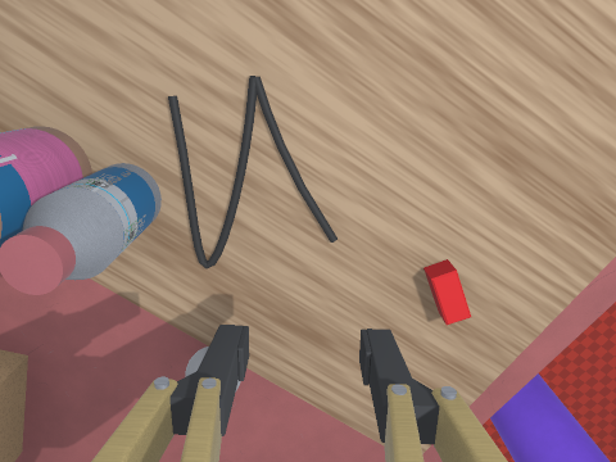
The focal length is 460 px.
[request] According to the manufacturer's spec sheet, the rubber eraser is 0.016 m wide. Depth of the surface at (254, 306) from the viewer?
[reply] 0.353 m
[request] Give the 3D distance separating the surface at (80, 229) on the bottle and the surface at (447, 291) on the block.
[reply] 0.24 m
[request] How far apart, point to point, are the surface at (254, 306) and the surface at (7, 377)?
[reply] 0.195 m
